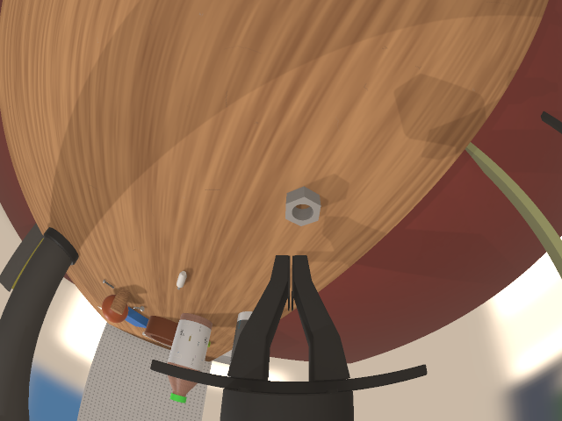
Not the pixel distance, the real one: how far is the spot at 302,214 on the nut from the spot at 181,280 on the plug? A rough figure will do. 19 centimeters
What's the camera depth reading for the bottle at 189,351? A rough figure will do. Depth: 32 centimeters.
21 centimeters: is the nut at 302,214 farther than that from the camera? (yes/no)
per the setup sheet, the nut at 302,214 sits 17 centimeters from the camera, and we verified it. no
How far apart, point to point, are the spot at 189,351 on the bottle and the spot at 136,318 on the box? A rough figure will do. 23 centimeters
